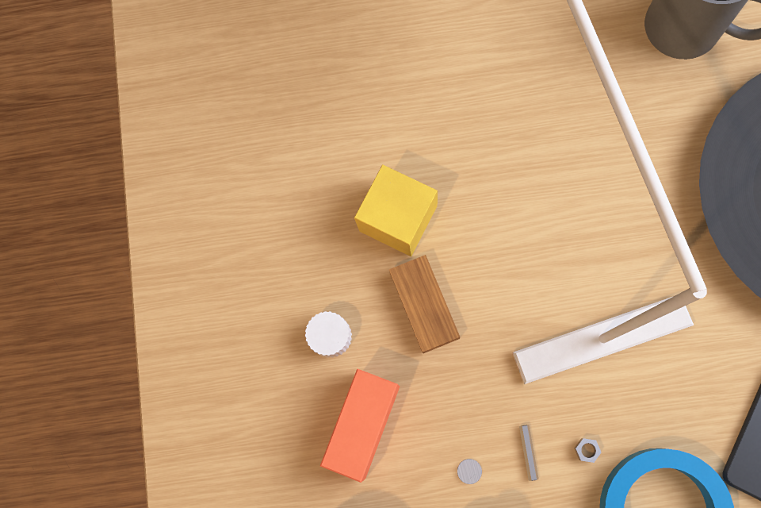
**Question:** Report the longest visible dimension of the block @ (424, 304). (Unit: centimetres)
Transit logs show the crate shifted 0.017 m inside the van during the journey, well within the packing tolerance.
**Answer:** 8.2cm

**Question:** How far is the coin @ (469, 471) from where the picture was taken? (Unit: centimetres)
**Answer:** 73.2cm

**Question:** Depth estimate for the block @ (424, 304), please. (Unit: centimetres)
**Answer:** 74.7cm

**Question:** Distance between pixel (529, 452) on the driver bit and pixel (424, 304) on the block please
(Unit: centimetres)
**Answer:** 16cm

